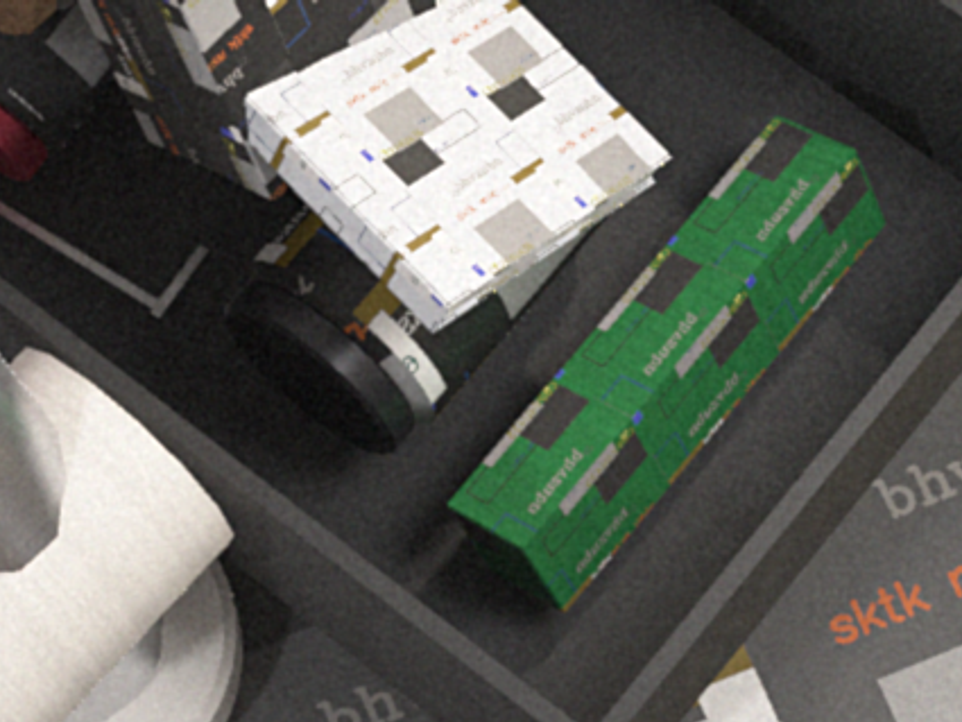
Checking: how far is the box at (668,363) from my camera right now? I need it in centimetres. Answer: Approx. 114.2 cm.
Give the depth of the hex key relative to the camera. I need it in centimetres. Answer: Approx. 120.4 cm.
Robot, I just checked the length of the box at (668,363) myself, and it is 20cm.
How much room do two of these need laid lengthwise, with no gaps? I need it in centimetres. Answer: 40 cm.
